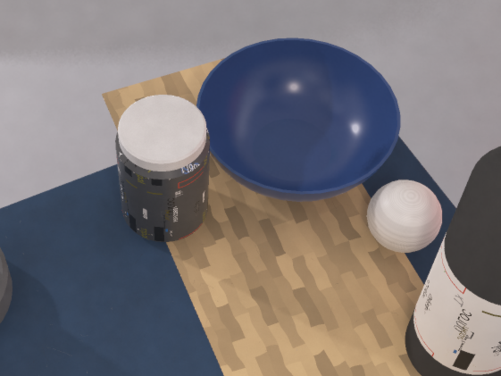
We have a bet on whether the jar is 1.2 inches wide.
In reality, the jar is 3.1 inches wide.
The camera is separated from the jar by 31.1 inches.
